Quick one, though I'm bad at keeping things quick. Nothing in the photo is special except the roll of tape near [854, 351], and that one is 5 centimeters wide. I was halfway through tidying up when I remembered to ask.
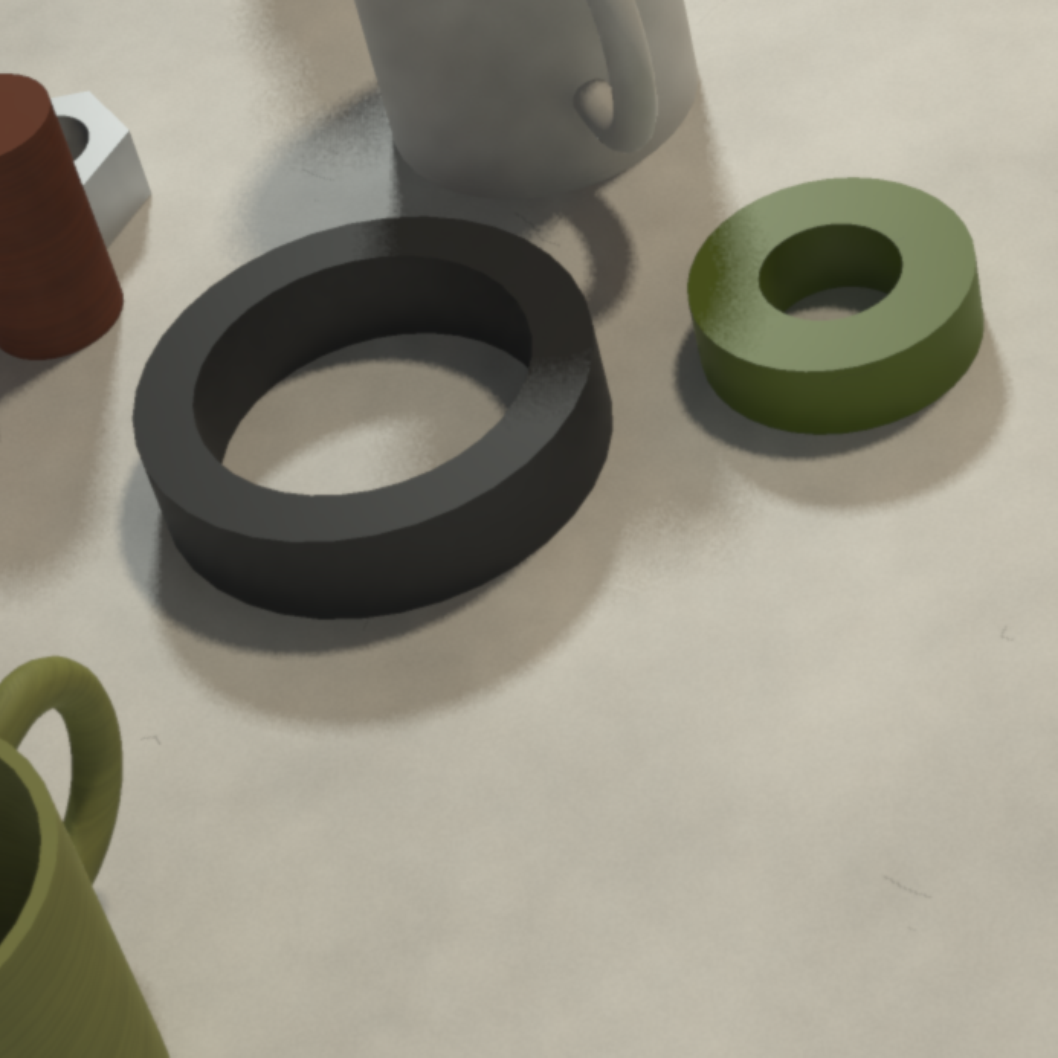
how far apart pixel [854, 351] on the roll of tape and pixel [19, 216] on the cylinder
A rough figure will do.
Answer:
It comes to 16 centimeters.
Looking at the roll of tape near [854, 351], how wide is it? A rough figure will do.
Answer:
From what you told me, 5 centimeters.
